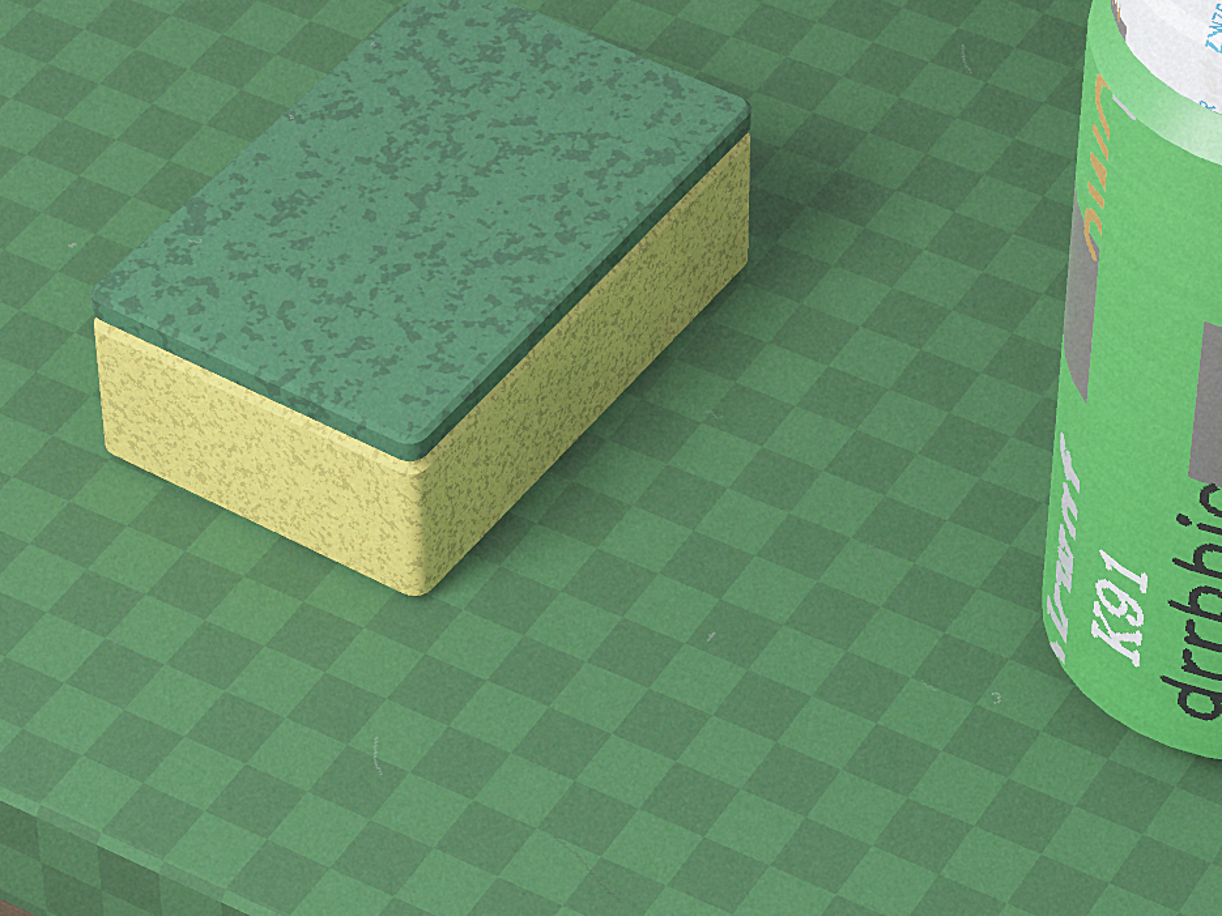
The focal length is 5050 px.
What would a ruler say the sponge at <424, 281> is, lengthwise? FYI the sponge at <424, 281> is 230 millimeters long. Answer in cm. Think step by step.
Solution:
Real size ≈ 23.0 cm, as given
There's nothing to calculate: the length is 23.0 cm.
